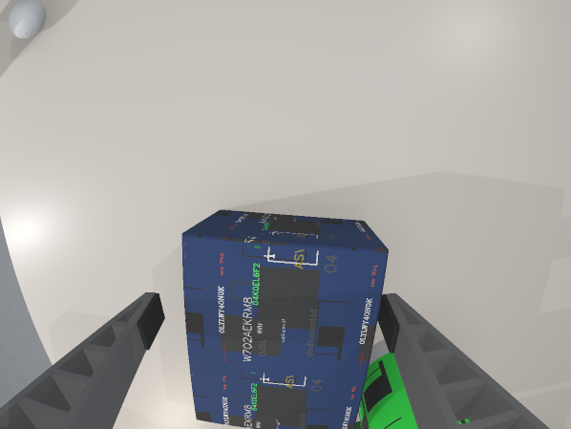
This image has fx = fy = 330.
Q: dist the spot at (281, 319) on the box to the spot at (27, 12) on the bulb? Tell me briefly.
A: That's roughly 24.2 cm.
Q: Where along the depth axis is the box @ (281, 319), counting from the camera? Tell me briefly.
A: About 12.2 cm.
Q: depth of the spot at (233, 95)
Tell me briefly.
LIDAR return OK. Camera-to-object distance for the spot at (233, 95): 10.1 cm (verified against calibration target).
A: 10.1 cm, as you mentioned.
